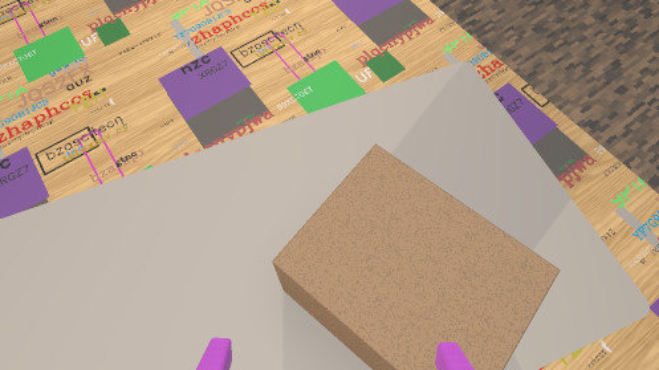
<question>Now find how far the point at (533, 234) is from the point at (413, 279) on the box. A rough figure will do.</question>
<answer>16 cm.</answer>
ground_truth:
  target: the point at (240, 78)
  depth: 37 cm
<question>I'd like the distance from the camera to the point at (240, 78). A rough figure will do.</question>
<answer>37 cm.</answer>
